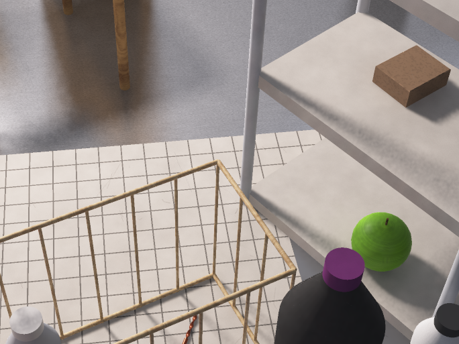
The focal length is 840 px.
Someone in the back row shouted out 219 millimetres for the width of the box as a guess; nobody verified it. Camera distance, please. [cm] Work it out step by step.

Real size ≈ 6.8 cm
Opposite edges: (384, 90), (437, 60)
Size in the image = √((437 - 384)² + (90 - 60)²) = 61 px
Distance = focal length · real size / size in the image = 840 · 6.8 / 61 = 93.6 cm
